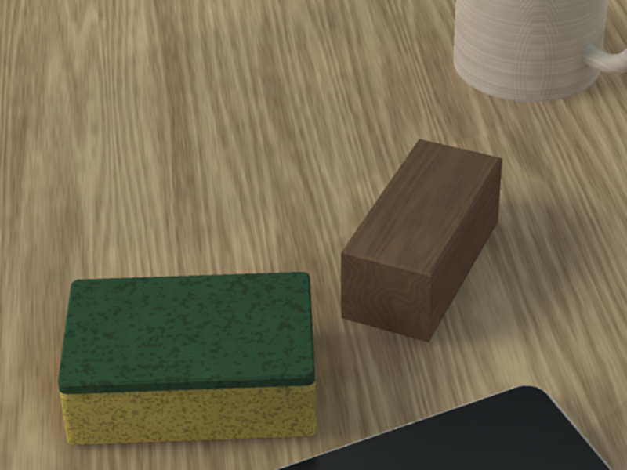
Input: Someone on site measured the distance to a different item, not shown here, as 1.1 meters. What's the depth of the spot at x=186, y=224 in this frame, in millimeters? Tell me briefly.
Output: 731mm.
